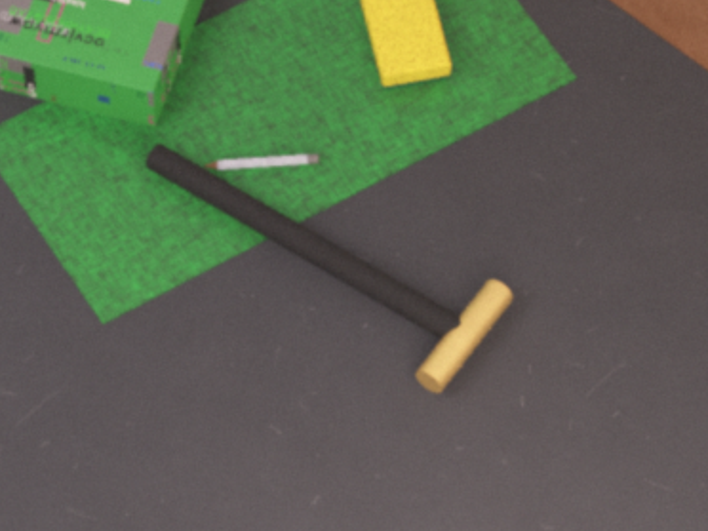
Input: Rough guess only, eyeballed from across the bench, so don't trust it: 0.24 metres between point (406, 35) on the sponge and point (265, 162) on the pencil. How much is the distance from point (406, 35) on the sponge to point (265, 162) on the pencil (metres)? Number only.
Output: 0.18
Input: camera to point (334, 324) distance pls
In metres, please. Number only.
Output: 4.18
